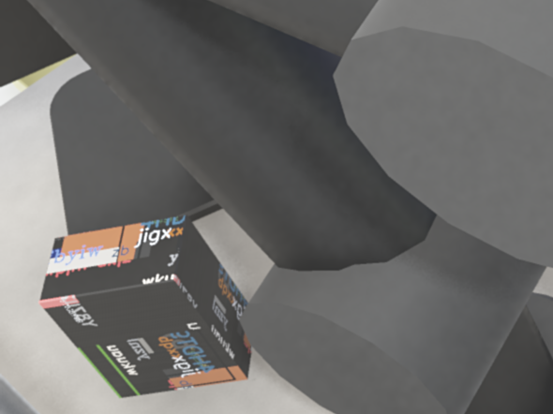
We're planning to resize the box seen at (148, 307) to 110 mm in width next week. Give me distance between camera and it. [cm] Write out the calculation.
Real size ≈ 10.4 cm
Edge pixels: (54, 321), (241, 293)
Size in pixels = √((241 − 54)² + (321 − 293)²) = 189 px
Focal length ≈ 1710 px
Depth = focal length × real size / size in pixels = 1710 × 10.4 / 189 = 94.1 cm
